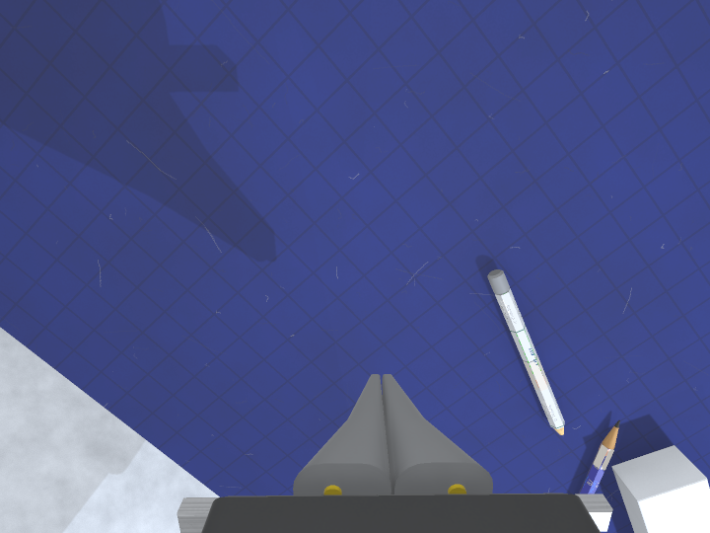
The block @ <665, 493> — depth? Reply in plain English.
The camera is 221 mm from the block @ <665, 493>.
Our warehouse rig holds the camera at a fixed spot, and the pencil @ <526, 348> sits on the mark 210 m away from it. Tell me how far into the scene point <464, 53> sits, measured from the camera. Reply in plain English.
The depth is 177 mm.
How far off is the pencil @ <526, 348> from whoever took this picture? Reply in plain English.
I think there's been a mix-up: it looks like 213 mm, not 210 m.
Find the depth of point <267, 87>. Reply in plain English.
Close to 181 mm.
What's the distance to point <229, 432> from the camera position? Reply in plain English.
Depth: 240 mm.
